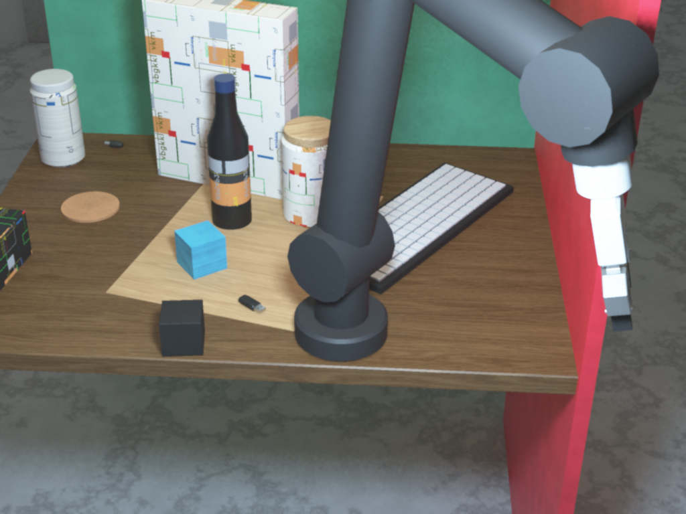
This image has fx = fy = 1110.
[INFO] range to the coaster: 1.69 metres
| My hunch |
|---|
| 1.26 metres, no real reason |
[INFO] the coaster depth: 1.69 metres
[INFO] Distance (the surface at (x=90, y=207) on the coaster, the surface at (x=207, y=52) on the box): 0.3 metres
